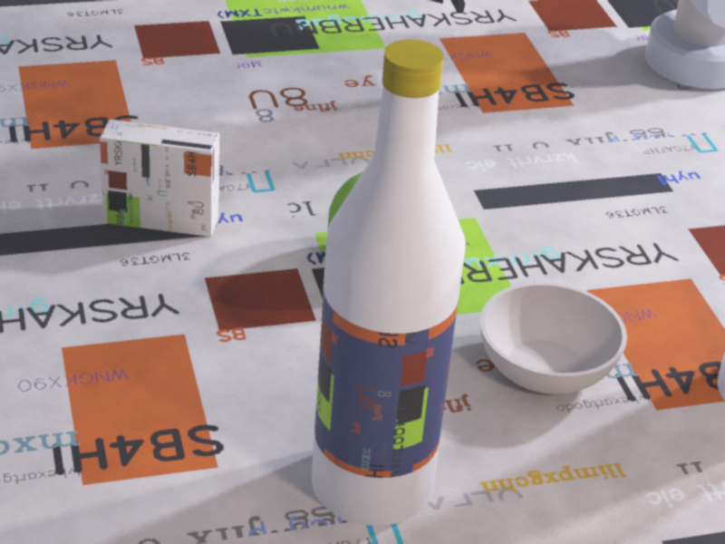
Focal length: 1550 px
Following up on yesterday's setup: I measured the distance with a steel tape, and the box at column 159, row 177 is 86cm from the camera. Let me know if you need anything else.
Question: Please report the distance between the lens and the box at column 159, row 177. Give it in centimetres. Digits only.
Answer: 86

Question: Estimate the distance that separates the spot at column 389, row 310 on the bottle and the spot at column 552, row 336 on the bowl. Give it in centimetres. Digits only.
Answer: 20.9

